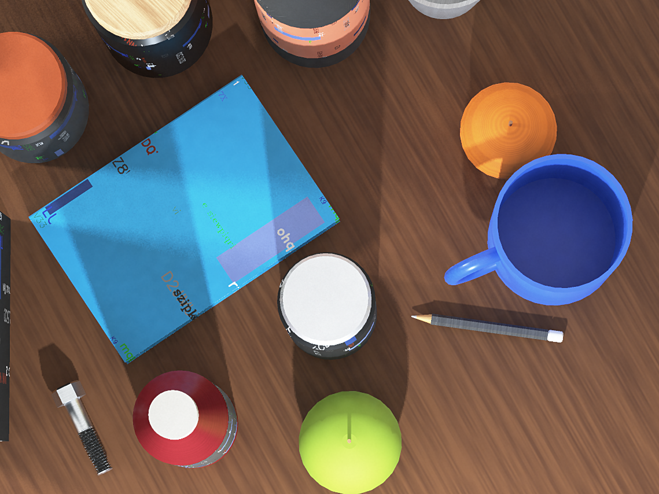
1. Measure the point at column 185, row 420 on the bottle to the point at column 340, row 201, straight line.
25 cm.
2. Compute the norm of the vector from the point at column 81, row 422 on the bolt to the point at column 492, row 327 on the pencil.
28 cm.
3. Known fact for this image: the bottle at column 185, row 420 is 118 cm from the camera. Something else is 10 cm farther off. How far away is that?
128 cm.
